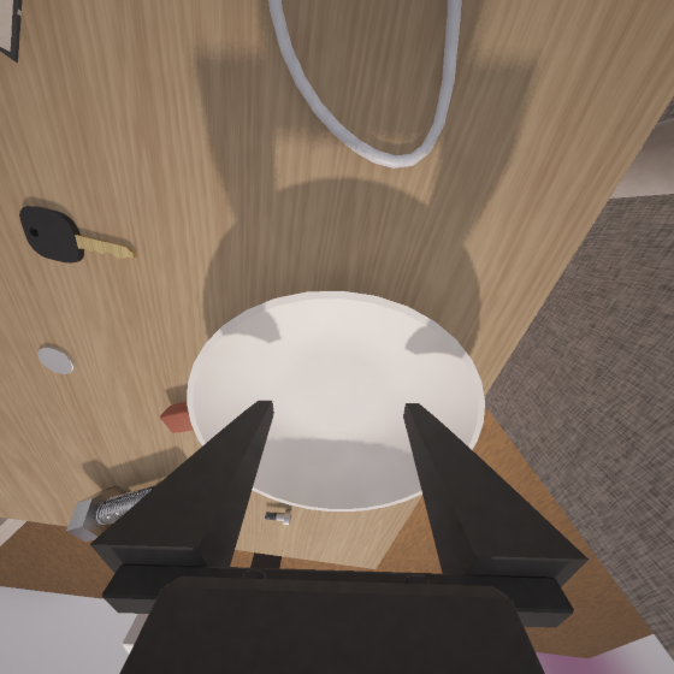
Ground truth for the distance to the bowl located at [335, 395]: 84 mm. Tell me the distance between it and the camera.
84 mm

